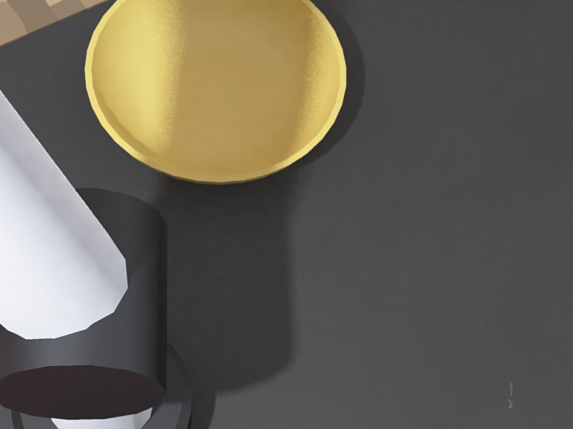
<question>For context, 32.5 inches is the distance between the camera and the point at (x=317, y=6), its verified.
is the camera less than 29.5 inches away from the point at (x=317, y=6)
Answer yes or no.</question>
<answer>No.</answer>
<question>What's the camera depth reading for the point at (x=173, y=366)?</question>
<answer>About 25.3 inches.</answer>
